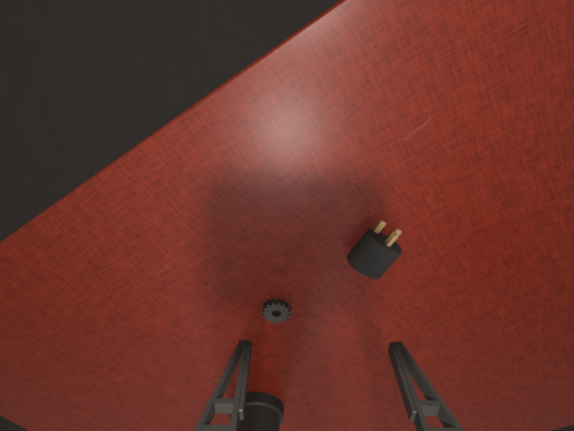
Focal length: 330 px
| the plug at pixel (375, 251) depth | 356 mm |
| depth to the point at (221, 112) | 316 mm |
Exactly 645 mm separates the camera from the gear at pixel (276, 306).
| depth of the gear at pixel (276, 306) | 645 mm |
